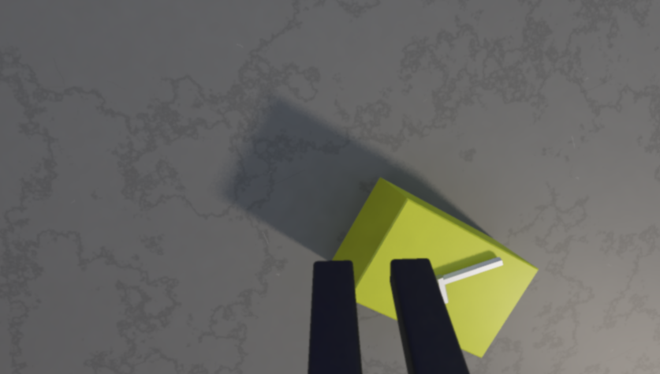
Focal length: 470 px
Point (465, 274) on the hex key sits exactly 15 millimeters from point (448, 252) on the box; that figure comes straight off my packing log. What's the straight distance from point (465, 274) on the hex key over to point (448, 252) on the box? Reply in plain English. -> A straight line from point (465, 274) on the hex key to point (448, 252) on the box would be 15 millimeters long.
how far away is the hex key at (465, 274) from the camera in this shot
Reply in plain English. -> The z-distance from the camera to the hex key at (465, 274) is 253 millimeters.
